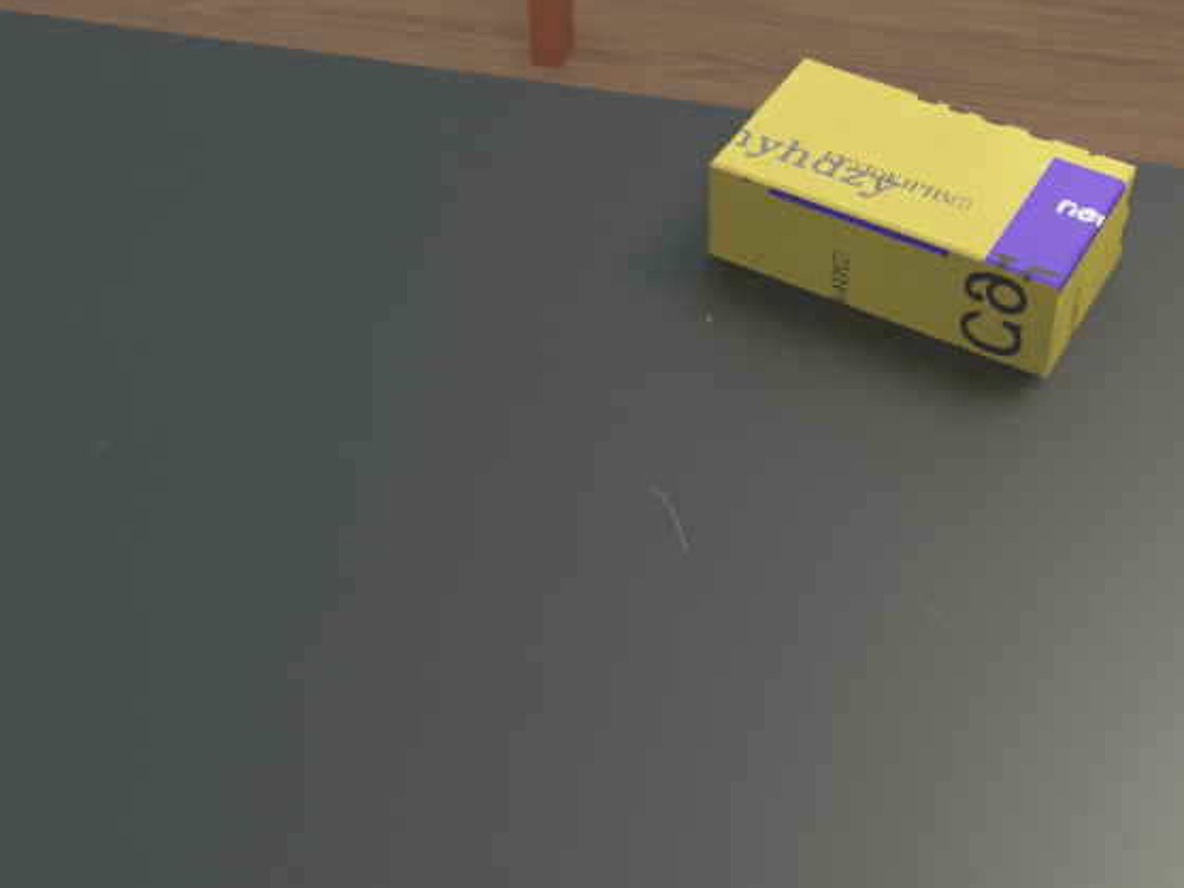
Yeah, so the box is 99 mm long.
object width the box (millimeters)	58
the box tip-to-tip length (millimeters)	99
